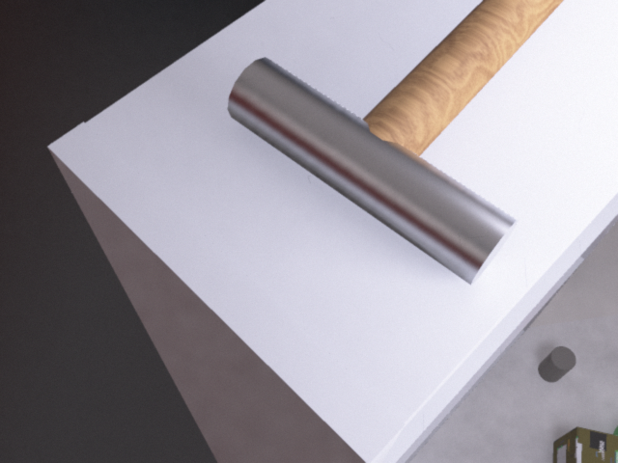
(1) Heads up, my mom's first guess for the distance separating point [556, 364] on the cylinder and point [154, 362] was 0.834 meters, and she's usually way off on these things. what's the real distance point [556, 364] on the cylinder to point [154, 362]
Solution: 1.058 meters
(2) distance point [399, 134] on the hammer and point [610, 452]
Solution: 0.699 meters
